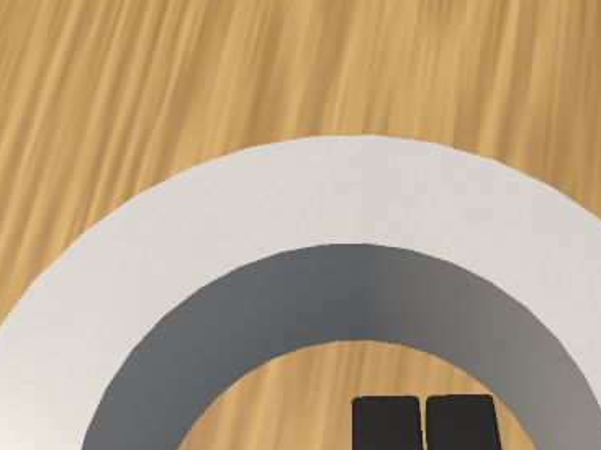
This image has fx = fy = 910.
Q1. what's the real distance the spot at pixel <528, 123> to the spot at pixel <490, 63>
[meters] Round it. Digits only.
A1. 0.02

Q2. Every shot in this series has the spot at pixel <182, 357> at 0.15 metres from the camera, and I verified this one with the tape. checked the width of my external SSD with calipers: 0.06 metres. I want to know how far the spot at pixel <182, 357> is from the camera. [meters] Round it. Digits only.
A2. 0.15

